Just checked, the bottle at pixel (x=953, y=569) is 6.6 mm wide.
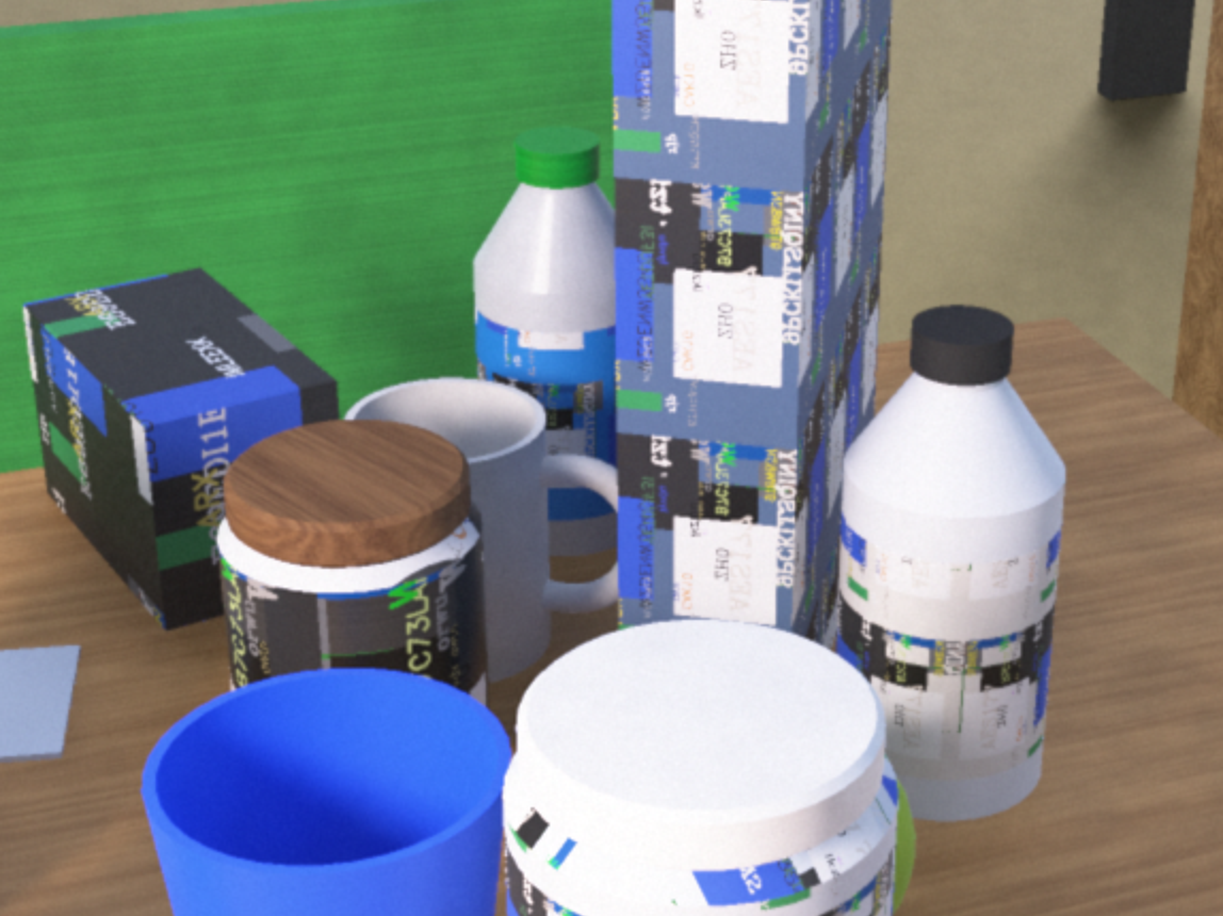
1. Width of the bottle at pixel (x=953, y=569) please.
It looks closer to 6.6 cm, so I'd double-check that 6.6 mm.
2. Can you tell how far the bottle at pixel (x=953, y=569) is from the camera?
about 68.4 cm
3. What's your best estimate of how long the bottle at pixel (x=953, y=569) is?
about 16 cm
